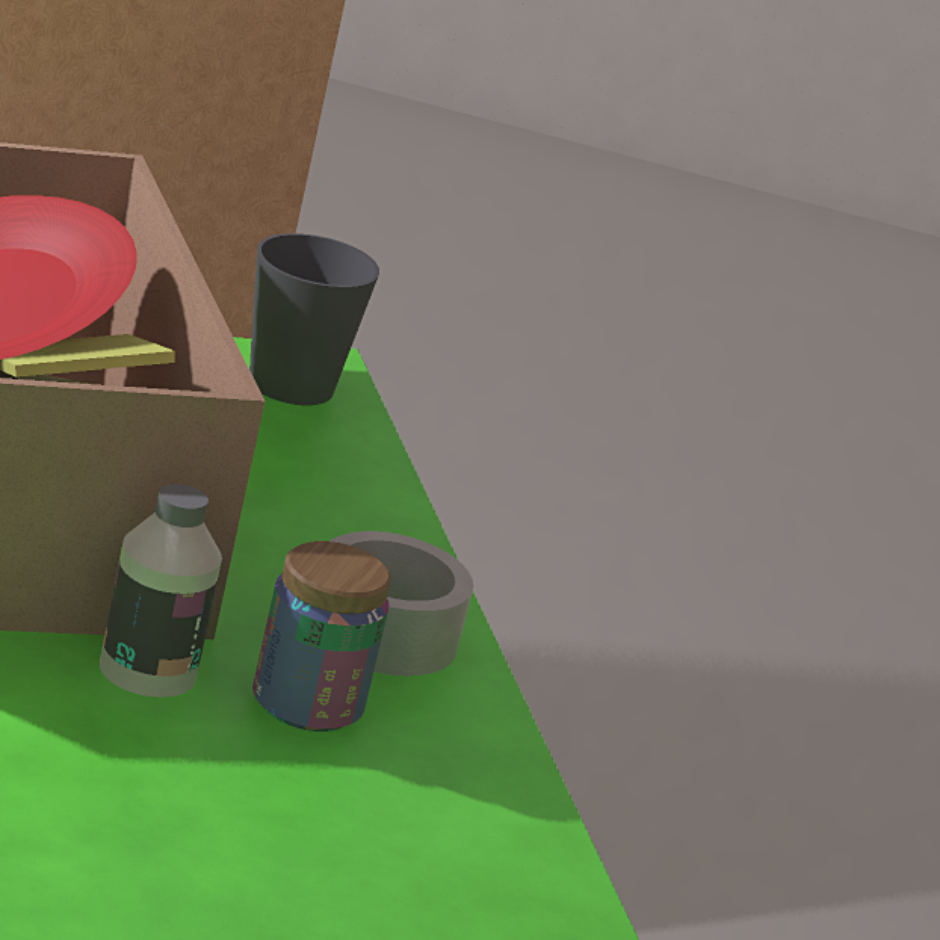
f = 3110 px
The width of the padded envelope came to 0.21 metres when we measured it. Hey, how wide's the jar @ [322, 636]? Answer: 0.07 metres
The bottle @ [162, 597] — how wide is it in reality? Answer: 0.06 metres
